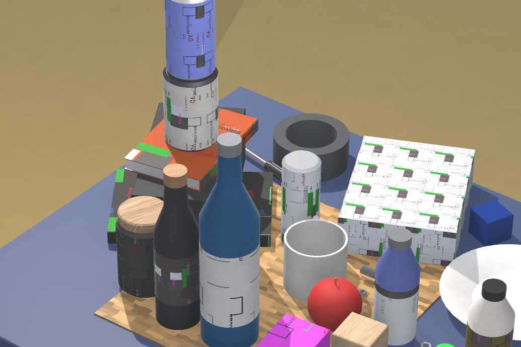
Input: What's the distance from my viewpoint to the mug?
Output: 2.53m
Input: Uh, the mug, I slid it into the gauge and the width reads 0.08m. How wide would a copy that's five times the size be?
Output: 0.4m
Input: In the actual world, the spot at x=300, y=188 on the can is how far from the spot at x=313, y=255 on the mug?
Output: 0.09m
